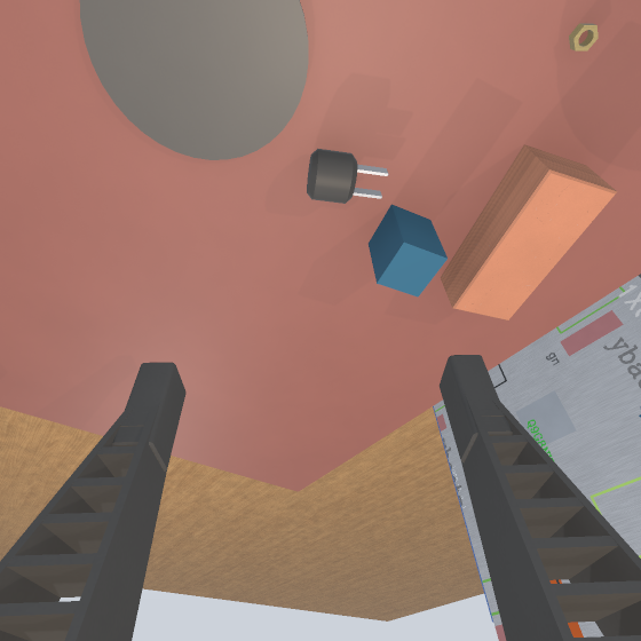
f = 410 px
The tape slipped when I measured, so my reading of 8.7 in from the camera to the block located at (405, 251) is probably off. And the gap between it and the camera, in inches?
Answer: 8.6 in
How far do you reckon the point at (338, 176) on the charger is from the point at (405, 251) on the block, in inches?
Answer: 2 in
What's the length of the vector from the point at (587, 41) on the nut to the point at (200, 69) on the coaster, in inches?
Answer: 6.9 in
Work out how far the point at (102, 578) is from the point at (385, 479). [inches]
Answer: 103.1 in
